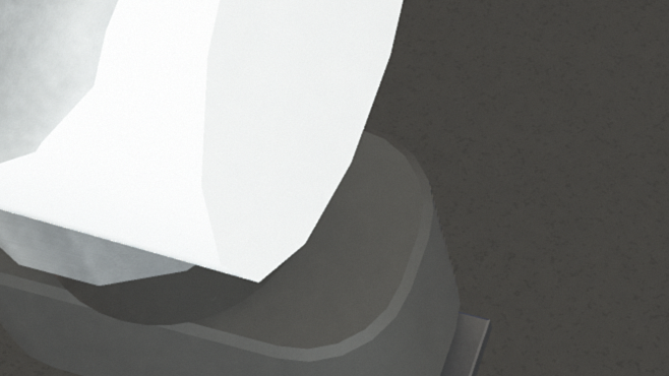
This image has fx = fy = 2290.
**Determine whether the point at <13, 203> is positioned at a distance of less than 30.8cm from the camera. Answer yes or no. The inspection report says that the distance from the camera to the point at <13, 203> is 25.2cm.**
yes

